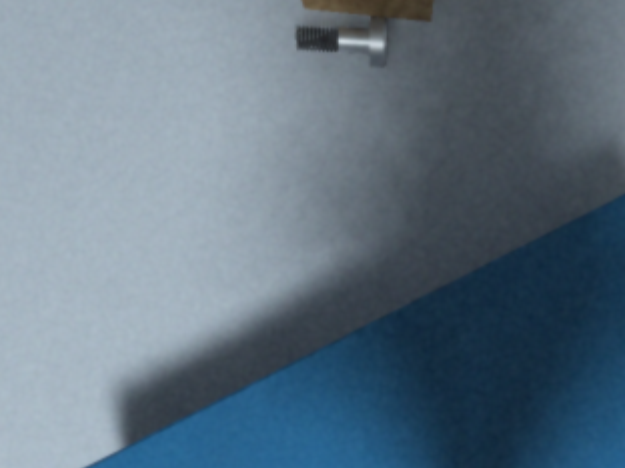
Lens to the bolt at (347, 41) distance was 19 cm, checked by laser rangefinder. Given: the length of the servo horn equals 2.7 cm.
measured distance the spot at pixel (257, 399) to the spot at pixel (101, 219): 7.3 cm
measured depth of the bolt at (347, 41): 19 cm
